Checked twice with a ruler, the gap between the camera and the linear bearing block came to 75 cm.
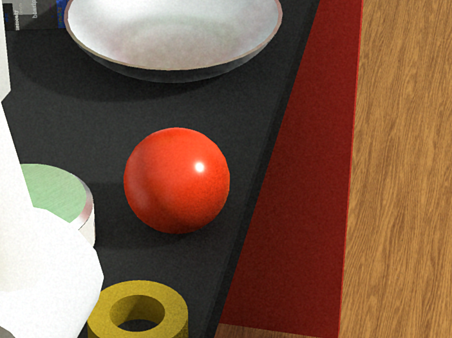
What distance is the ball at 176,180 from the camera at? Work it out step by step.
True span ≈ 6.5 cm
Edge pixels: (123, 180), (229, 180)
Apparent span = 229 − 123 = 106 px
Focal length ≈ 1430 px
Distance from the camera = focal length × true span ÷ apparent span = 1430 × 6.5 ÷ 106 = 87.7 cm
